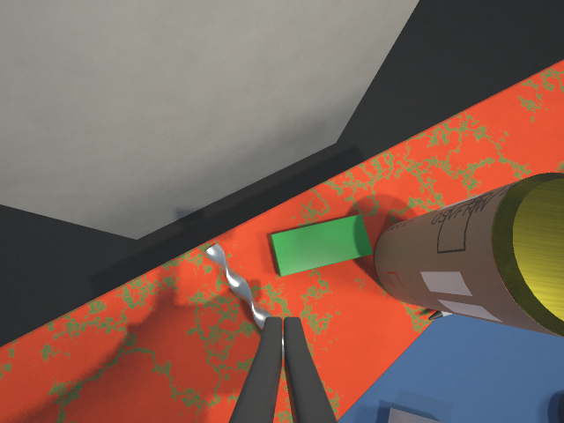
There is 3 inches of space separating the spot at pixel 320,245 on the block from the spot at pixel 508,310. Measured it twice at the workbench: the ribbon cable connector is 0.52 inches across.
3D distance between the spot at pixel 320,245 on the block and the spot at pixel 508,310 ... 3 inches
